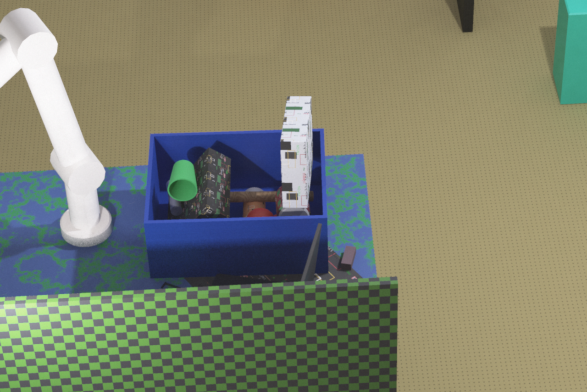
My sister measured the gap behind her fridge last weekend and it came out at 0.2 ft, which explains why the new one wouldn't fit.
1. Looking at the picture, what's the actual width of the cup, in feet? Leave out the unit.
0.2
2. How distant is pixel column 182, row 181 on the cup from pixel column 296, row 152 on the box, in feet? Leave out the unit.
1.1
